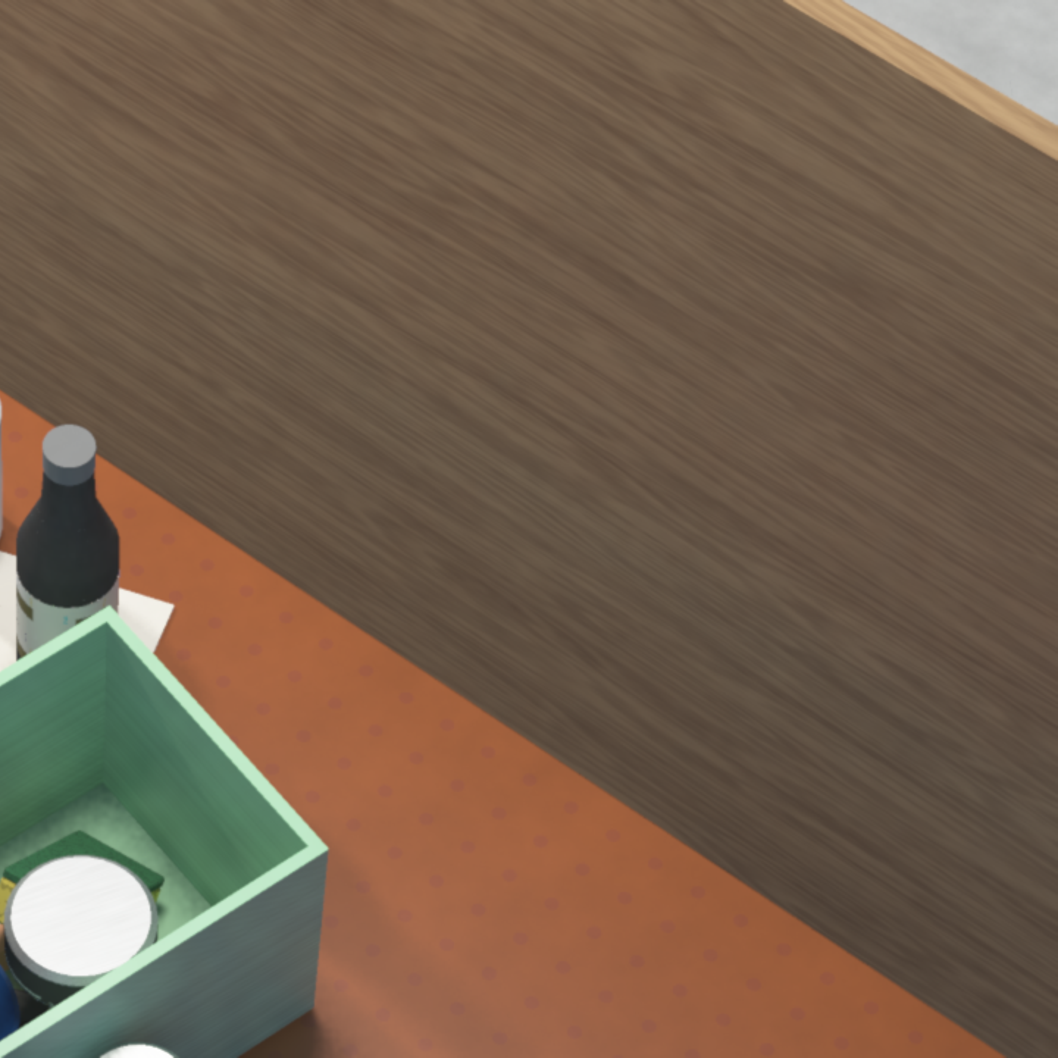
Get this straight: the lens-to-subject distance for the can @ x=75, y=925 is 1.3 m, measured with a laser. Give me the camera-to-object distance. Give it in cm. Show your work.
Depth = 130.0 cm (as stated)
Answer: 130.0 cm
